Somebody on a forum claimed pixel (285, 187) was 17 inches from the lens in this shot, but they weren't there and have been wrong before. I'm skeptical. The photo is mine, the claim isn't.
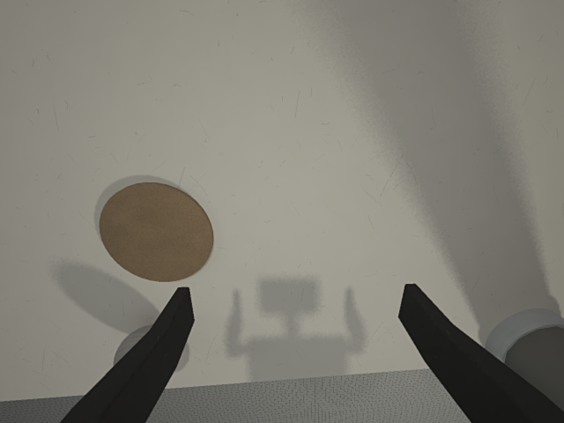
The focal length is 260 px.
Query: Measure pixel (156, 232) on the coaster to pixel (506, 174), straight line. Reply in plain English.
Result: Close to 12.4 inches.
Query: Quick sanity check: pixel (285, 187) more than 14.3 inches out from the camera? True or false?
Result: False
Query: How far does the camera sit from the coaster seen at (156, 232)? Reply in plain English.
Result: Close to 9 inches.
